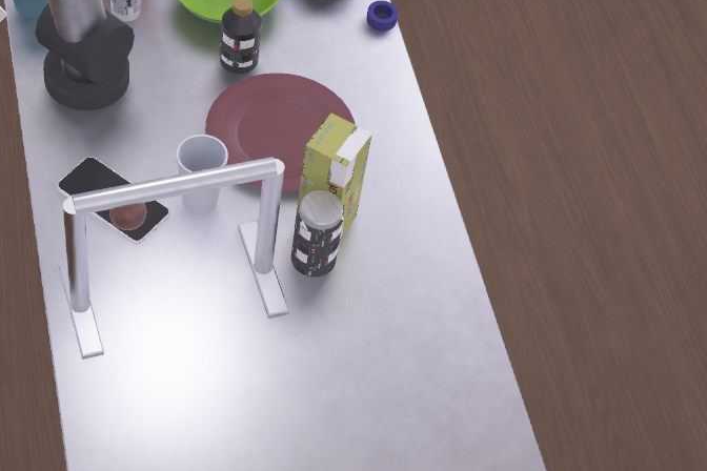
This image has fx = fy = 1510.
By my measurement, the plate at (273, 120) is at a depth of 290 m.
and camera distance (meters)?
290 m can't be right. It looks like about 2.31 m.
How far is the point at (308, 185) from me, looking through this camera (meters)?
About 2.11 m
